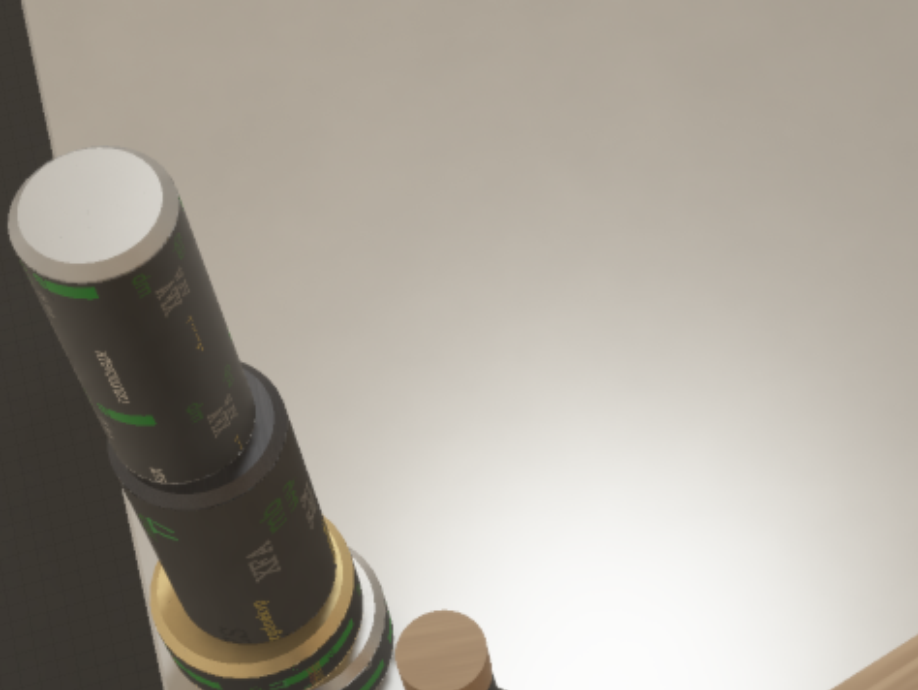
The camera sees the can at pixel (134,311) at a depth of 669 mm.
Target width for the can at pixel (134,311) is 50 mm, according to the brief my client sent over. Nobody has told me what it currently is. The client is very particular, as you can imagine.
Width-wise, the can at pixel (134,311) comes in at 51 mm.
